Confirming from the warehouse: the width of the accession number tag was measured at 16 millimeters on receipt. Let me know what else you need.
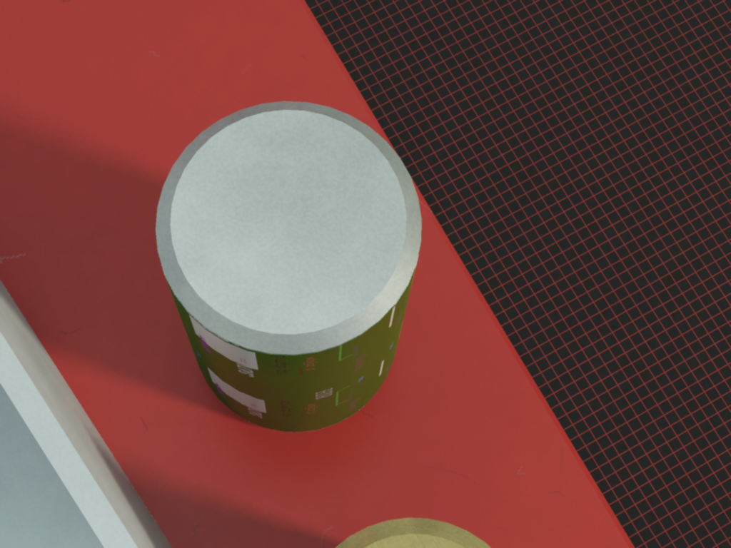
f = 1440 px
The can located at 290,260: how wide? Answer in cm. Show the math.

Depth ~ 35.5 cm
Edges: (155, 233), (408, 294)
Apparent span = sqrt((408 - 155)**2 + (294 - 233)**2) = 260 px
Physical span = depth * apparent span / focal length = 35.5 * 260 / 1440 = 6.4 cm
